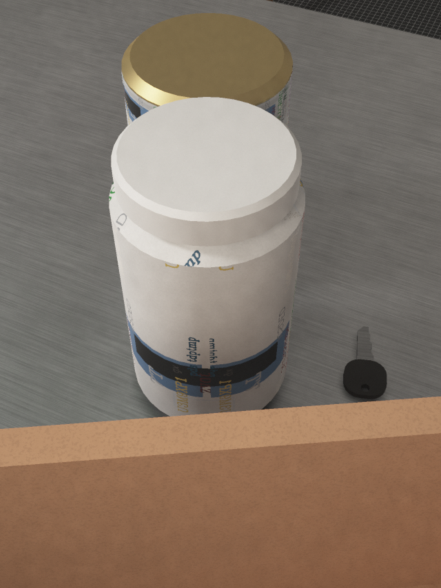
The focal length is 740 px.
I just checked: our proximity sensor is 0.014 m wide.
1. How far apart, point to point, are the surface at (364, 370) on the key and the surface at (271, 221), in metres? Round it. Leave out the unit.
0.13
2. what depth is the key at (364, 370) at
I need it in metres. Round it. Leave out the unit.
0.34
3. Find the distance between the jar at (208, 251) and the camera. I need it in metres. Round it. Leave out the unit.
0.24
